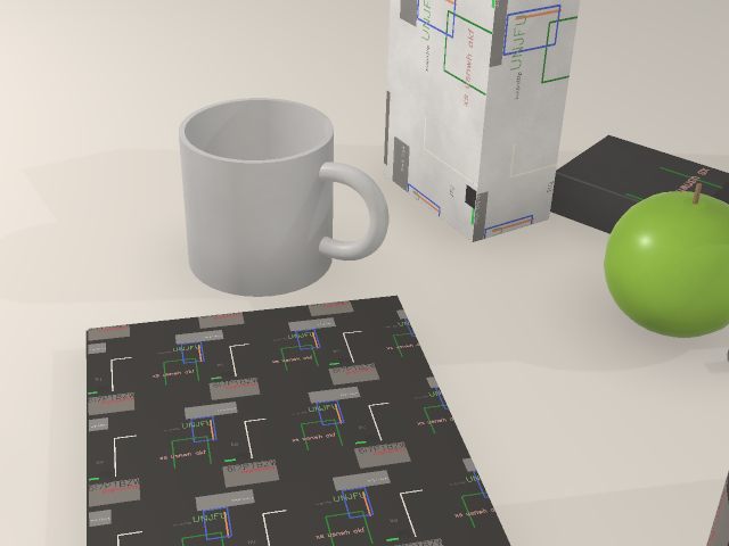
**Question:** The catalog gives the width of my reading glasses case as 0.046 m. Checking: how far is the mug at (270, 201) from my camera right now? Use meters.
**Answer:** 0.507 m

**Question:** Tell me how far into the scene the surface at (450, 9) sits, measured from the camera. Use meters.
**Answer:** 0.546 m

